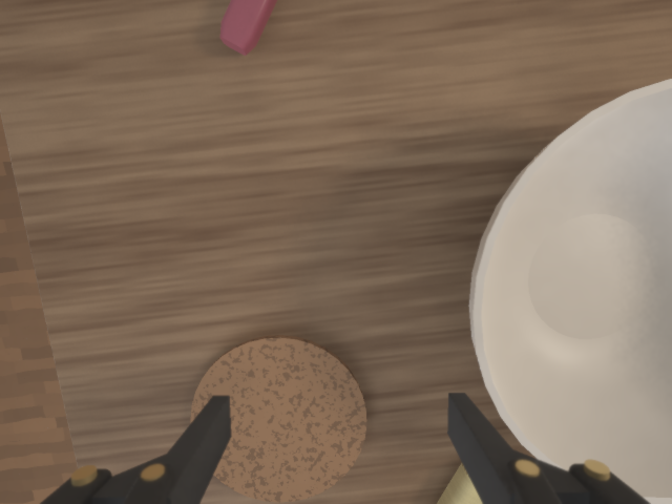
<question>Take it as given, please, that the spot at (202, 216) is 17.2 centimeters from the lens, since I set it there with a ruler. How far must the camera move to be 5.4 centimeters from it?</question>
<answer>11.8 centimeters.</answer>
